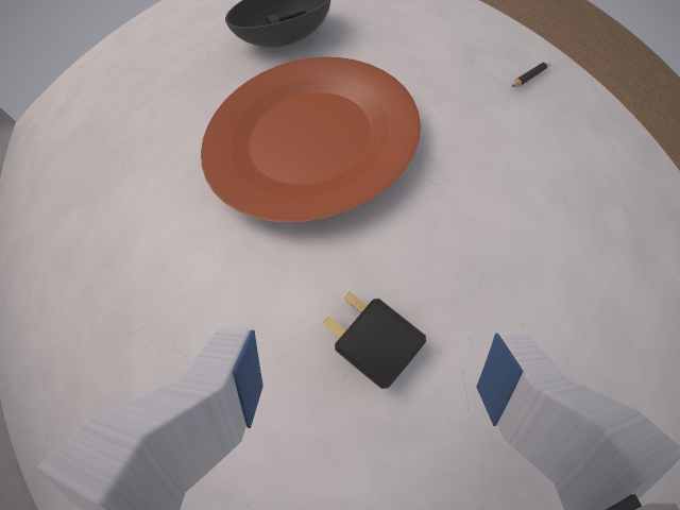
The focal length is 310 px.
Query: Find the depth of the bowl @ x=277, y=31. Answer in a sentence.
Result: That's 28.1 centimeters.
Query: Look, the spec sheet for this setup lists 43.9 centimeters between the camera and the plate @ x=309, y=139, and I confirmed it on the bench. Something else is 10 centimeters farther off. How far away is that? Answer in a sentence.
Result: It works out to 53.9 centimeters.
